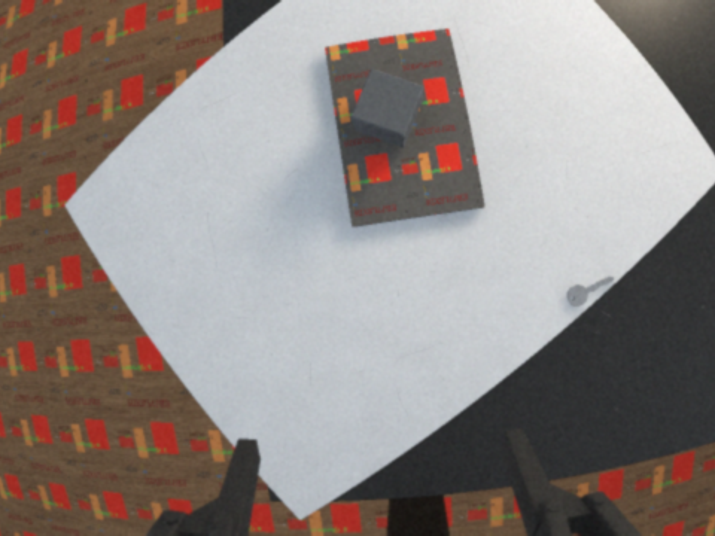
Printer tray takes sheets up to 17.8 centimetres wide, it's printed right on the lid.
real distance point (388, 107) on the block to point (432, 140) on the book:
6.3 centimetres.
